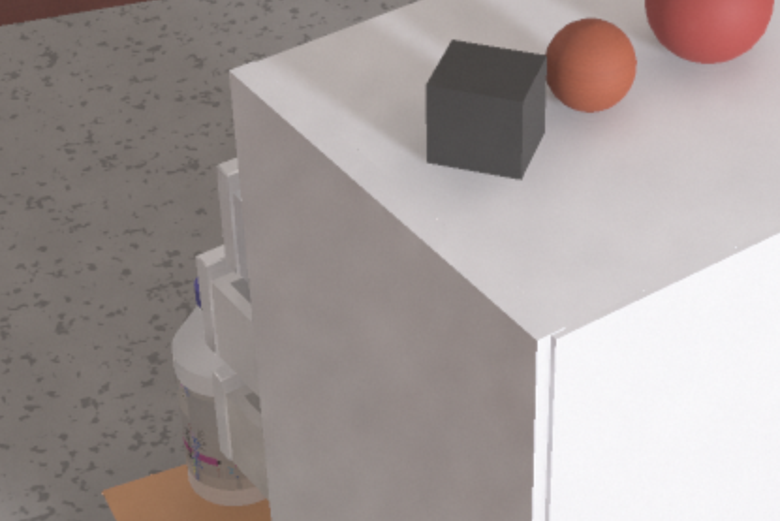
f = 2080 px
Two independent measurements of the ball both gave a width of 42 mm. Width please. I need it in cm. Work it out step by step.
Actual size: about 4.2 cm (from the question)
Answer: 4.2 cm
